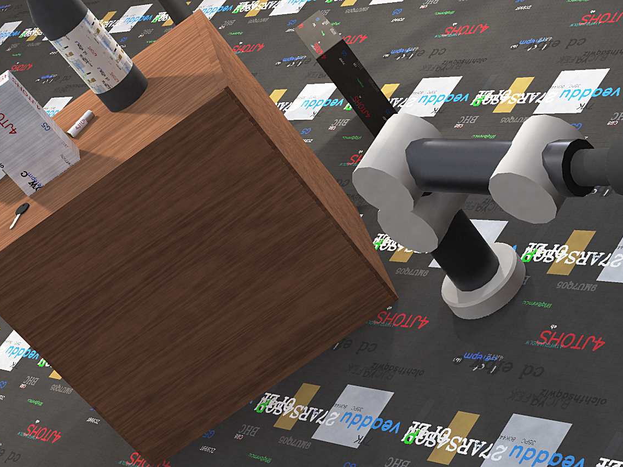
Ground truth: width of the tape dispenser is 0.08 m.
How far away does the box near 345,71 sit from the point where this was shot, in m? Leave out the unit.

2.74

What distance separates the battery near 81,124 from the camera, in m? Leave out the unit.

2.42

